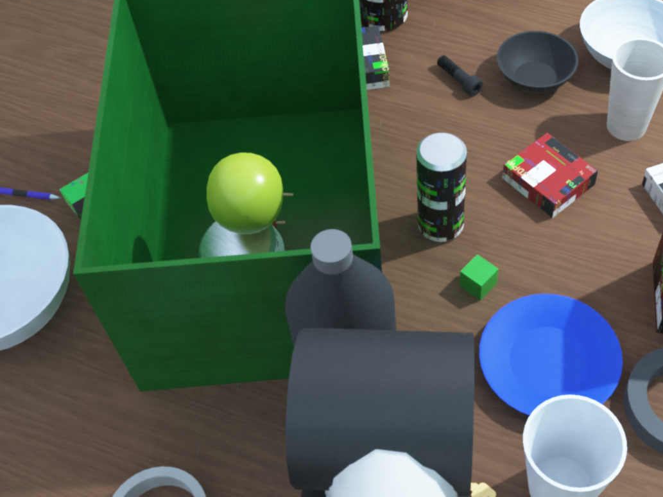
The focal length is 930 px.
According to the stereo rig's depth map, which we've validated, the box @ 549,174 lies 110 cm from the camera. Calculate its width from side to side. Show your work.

Distance from the camera = 110.0 cm (given)
Opposite edges: (521, 151), (578, 197)
Span in pixels = sqrt((578 - 521)^2 + (197 - 151)^2) = 73 px
Real span = distance from the camera * span in pixels / focal length = 110.0 * 73 / 930 = 8.6 cm
